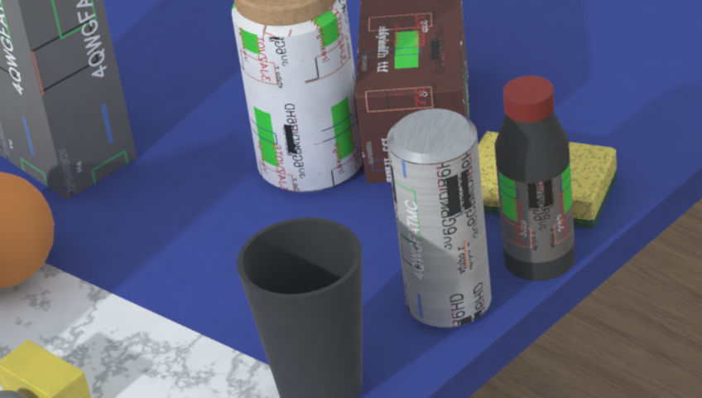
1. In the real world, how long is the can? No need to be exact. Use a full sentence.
The true length of the can, not its pixel size, is 14 cm.
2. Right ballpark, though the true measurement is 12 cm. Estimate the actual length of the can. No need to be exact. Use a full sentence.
The overall length of the can works out to 12 cm.
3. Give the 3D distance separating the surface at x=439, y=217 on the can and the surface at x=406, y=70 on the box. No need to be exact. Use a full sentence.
The segment joining the surface at x=439, y=217 on the can and the surface at x=406, y=70 on the box has a length of 16 cm.
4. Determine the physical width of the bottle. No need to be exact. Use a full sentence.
The width of the bottle is 4 cm.
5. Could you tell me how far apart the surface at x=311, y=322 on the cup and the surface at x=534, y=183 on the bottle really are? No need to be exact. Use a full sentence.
In the real scene, the surface at x=311, y=322 on the cup and the surface at x=534, y=183 on the bottle are separated by 15 cm, point to point.
